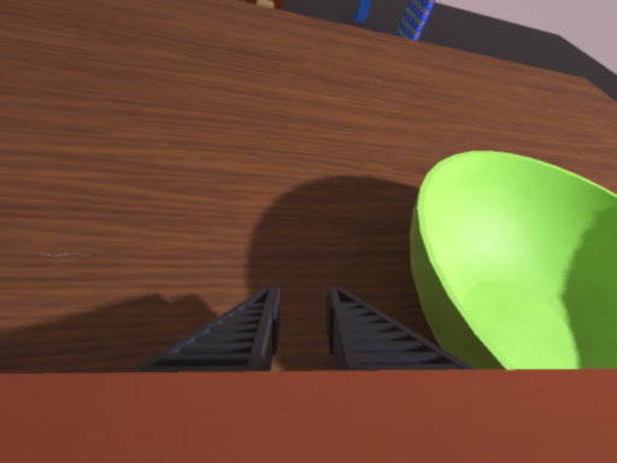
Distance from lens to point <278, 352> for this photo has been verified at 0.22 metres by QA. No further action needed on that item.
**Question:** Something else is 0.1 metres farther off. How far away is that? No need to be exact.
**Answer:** It works out to 0.32 metres.

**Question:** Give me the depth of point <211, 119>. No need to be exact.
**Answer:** The depth is 0.36 metres.

